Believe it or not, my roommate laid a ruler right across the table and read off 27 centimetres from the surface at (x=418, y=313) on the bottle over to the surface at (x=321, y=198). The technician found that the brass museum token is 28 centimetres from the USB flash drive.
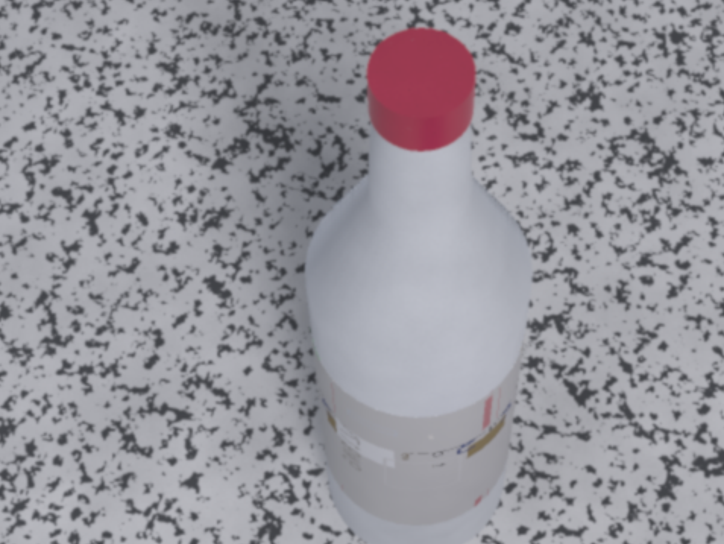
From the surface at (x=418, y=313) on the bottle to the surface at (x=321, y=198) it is 27 centimetres.
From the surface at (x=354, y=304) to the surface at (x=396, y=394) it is 4.1 centimetres.
